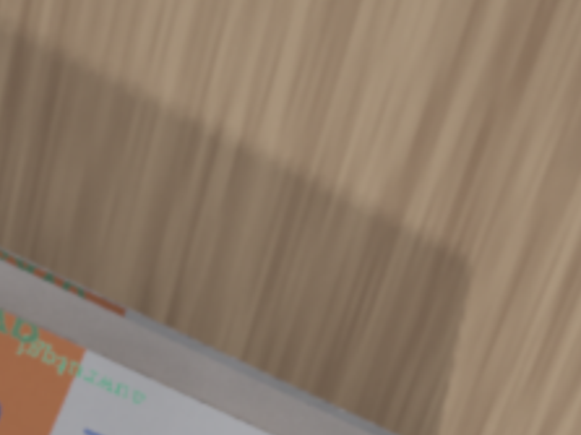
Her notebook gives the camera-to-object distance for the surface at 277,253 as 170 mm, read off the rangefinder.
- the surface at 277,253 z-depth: 170 mm
